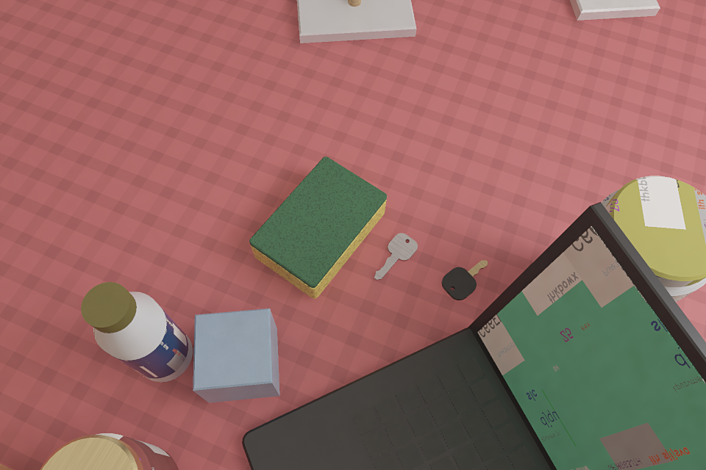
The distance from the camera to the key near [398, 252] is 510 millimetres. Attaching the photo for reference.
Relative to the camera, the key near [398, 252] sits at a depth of 510 millimetres.
